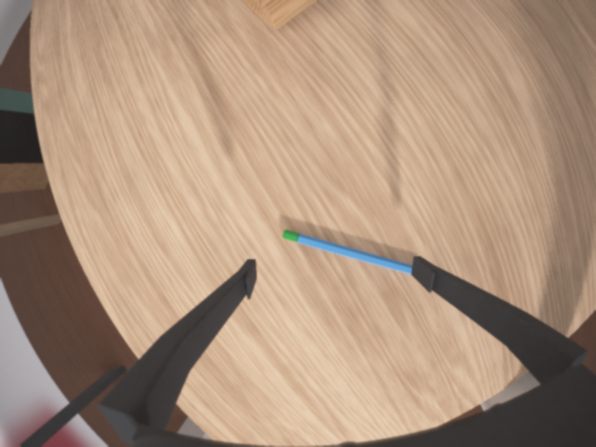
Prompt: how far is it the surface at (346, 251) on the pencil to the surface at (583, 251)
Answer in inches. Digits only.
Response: 10.3

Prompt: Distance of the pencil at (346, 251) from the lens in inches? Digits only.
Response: 7.2

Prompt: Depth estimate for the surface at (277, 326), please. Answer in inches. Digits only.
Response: 8.2

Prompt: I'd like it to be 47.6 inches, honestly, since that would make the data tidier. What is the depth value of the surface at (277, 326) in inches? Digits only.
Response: 8.2

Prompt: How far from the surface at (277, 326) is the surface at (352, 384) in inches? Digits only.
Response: 3.6

